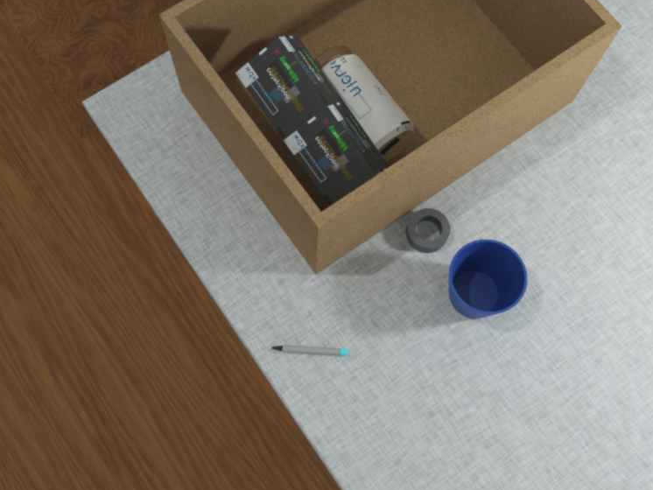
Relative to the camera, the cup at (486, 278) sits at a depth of 0.98 m.
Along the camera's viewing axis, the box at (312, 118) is 0.9 m out.
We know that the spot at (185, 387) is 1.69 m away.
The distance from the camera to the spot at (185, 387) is 1.69 m.
